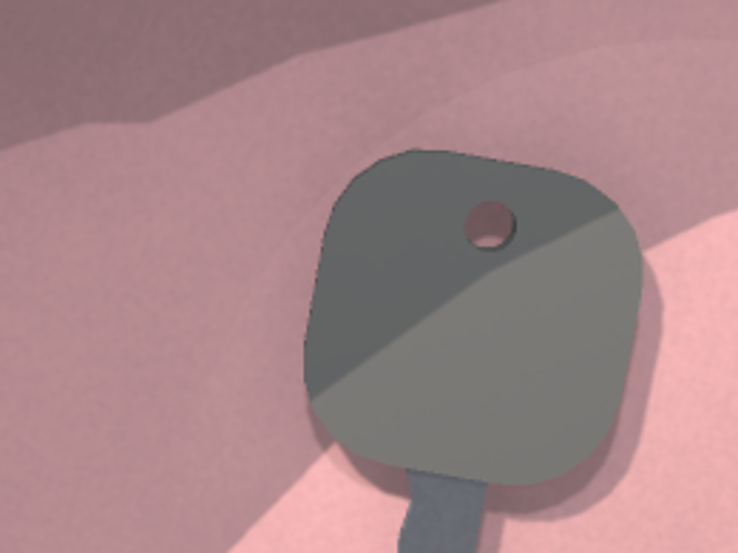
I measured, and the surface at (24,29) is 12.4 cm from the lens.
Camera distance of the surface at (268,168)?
13.3 cm.

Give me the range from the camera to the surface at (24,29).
12.4 cm.

